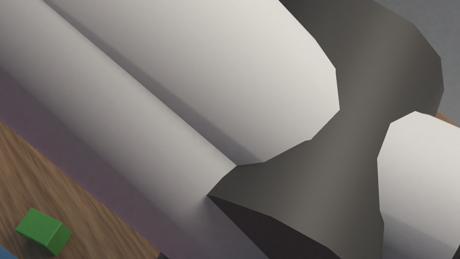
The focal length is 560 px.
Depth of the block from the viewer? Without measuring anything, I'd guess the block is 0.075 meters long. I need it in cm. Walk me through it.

Actual size ~ 4.2 cm
Edge pixels: (21, 219), (65, 242)
Size in pixels = sqrt((65 - 21)**2 + (242 - 219)**2) = 50 px
Distance = focal length * actual size / size in pixels = 560 * 4.2 / 50 = 47.0 cm
